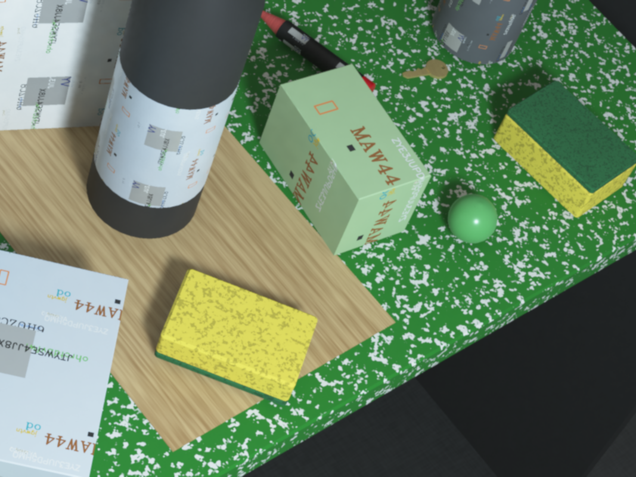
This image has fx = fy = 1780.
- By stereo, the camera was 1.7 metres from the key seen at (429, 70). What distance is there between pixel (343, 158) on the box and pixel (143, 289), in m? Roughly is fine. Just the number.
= 0.2
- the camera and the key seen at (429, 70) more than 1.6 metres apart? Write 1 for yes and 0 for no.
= 1
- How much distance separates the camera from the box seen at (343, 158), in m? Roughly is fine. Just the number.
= 1.5
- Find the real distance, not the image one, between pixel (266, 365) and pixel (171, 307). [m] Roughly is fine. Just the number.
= 0.1
